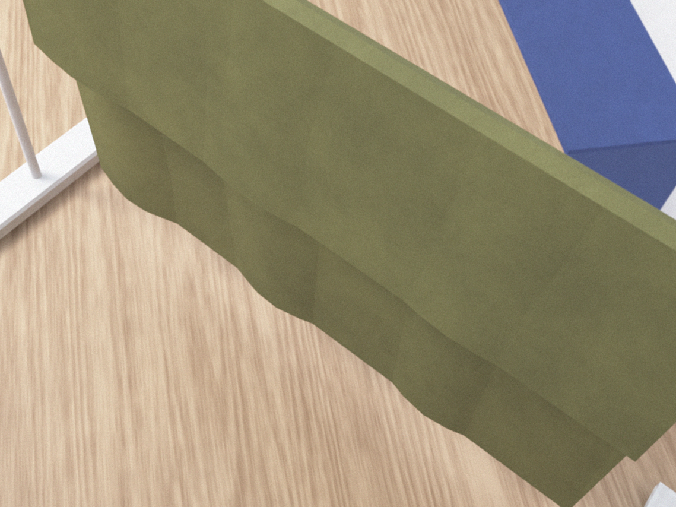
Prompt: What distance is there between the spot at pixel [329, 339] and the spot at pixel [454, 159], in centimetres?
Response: ~27.4 cm.

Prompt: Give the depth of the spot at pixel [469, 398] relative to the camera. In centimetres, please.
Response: ~42.4 cm.

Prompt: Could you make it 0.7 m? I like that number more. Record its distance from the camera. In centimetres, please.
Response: ~42.4 cm.

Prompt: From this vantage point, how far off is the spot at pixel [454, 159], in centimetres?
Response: ~28.8 cm.

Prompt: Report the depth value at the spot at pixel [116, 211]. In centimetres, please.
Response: ~58.5 cm.

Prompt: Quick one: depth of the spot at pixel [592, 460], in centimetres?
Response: ~39 cm.

